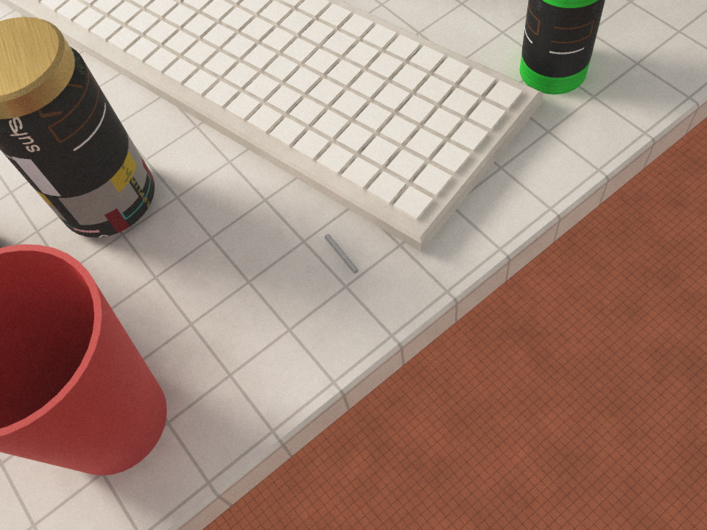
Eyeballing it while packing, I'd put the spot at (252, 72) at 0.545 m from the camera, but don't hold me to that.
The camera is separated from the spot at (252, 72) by 0.465 m.
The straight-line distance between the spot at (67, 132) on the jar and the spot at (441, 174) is 0.202 m.
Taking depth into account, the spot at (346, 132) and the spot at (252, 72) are 0.083 m apart.
